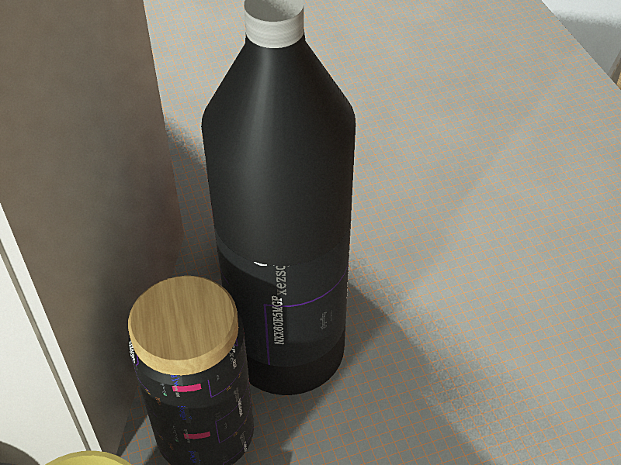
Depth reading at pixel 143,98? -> 58.3 cm.
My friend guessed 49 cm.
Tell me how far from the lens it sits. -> 58.3 cm.
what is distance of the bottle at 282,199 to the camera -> 47.5 cm.
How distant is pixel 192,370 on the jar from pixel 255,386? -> 15.2 cm.
